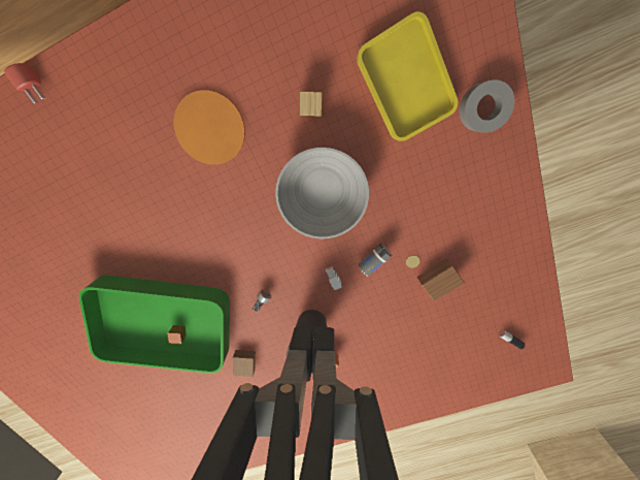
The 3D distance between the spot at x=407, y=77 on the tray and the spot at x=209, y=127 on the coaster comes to 27 centimeters.
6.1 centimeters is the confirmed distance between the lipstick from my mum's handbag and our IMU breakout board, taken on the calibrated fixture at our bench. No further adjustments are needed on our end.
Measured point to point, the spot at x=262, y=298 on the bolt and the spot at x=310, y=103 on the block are 30.5 centimeters apart.
